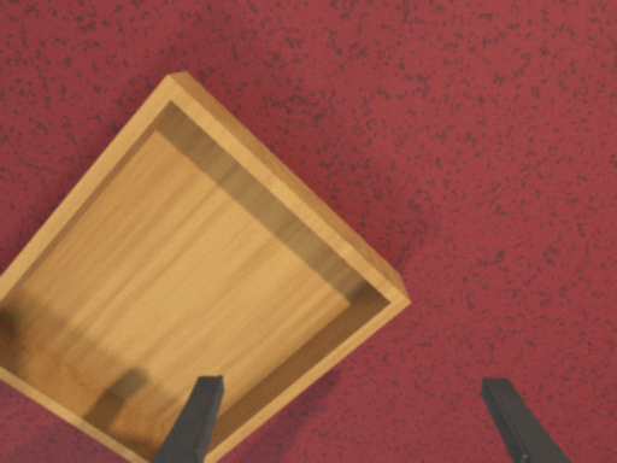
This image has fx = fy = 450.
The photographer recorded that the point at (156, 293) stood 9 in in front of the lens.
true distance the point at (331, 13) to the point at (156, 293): 6 in
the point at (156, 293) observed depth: 9 in
